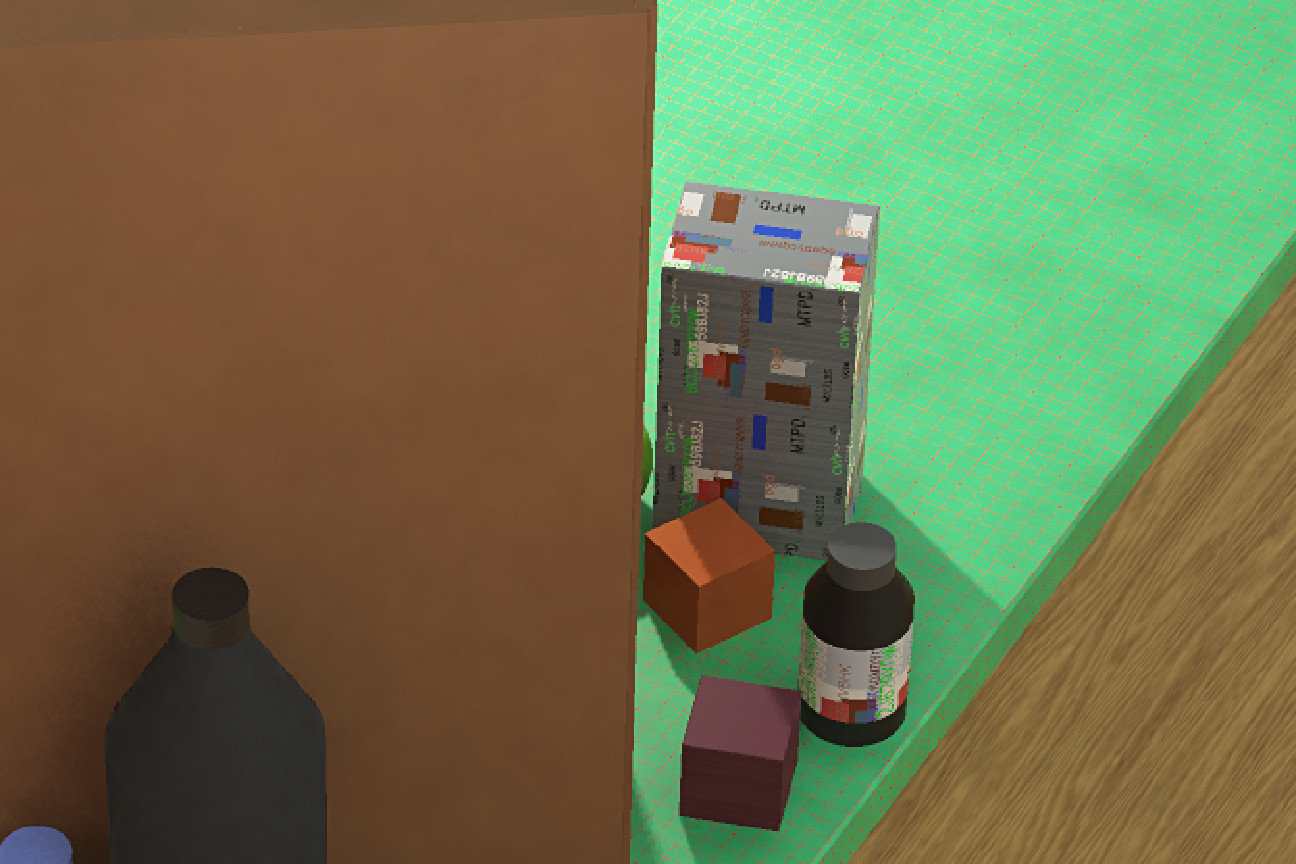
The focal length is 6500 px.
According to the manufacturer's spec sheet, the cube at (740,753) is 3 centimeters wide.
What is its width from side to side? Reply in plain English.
3 centimeters
